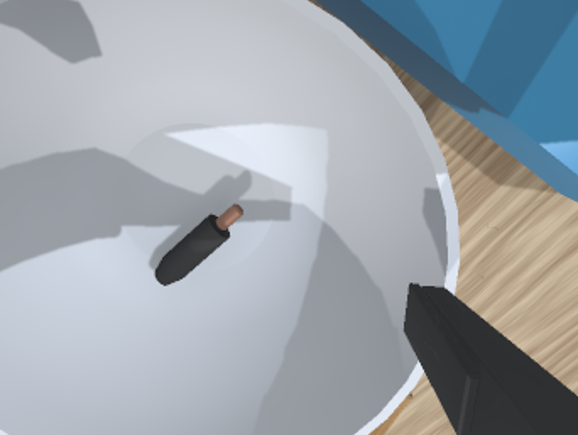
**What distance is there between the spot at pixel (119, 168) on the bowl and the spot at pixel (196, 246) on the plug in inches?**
1.7 inches.

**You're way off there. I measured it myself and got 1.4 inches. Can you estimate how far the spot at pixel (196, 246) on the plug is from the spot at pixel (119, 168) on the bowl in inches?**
1.4 inches.

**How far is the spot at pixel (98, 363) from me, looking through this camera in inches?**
5.2 inches.

